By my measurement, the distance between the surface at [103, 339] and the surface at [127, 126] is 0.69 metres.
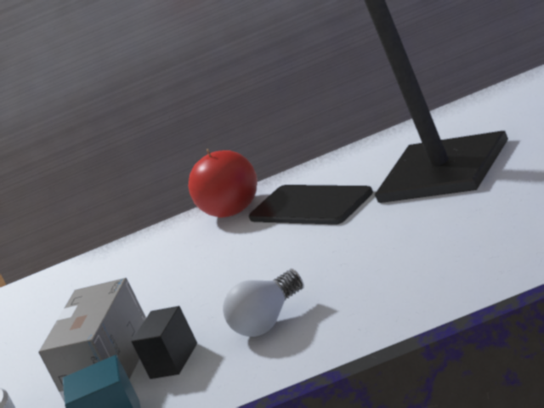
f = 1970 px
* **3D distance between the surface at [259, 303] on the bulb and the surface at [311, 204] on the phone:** 0.27 metres.
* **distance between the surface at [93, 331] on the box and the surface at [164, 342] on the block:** 0.07 metres.
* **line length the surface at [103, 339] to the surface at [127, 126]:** 0.69 metres.
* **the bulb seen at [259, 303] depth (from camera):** 2.01 metres.
